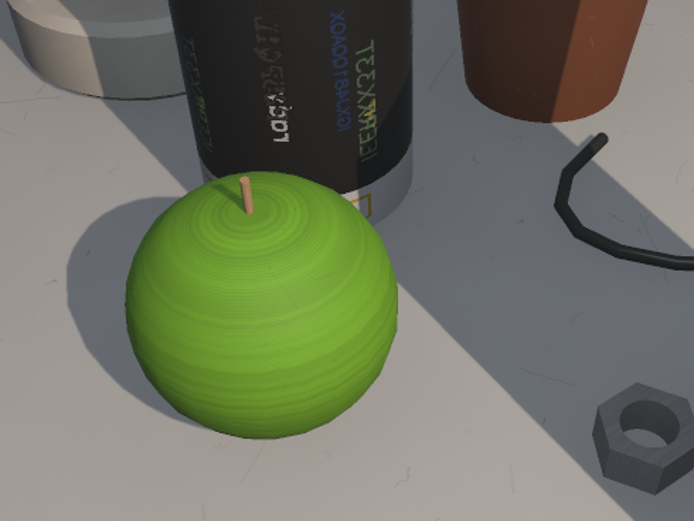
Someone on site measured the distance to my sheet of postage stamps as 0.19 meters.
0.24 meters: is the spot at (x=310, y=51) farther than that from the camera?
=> yes
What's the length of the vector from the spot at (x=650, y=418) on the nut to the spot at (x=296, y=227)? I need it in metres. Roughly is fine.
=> ~0.12 meters
